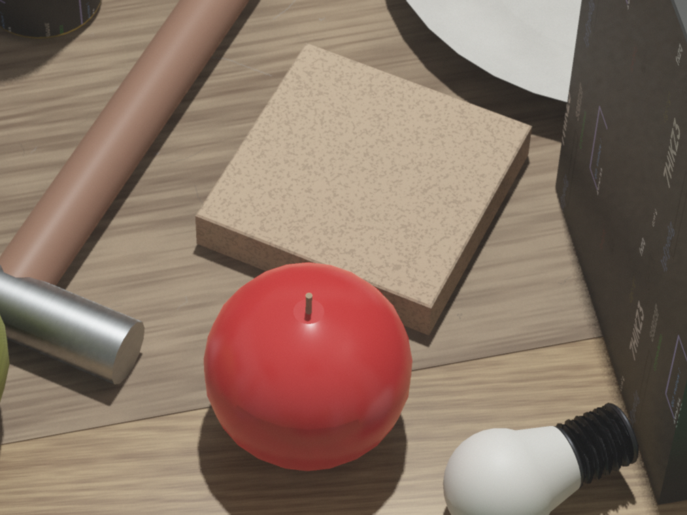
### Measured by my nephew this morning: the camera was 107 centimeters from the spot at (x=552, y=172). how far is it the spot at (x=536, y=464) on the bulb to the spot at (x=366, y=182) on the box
16 centimeters

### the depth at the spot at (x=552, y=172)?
107 centimeters

